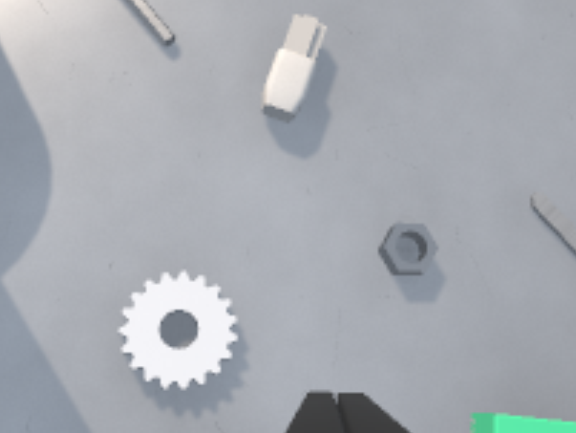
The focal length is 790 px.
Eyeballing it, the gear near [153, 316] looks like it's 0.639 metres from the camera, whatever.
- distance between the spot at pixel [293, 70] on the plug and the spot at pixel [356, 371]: 0.1 metres
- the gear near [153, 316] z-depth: 0.239 metres
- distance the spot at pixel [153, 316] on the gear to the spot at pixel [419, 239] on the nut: 0.09 metres
